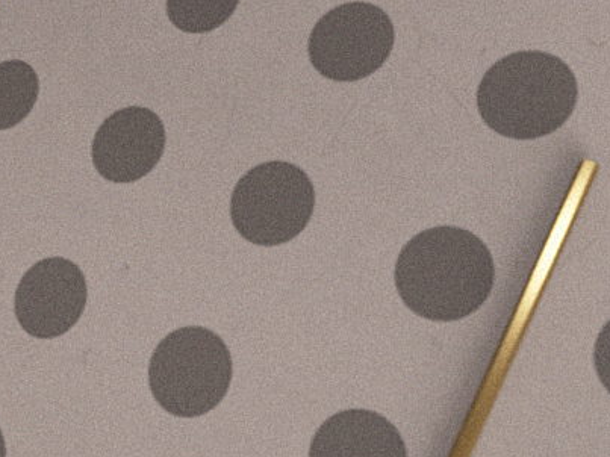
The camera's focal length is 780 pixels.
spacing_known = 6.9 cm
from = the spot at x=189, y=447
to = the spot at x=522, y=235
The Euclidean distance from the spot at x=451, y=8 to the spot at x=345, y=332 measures 6.3 cm.
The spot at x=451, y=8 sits 14.8 cm from the camera.
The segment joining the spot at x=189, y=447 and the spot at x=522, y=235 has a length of 6.9 cm.
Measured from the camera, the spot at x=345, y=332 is 13.6 cm away.
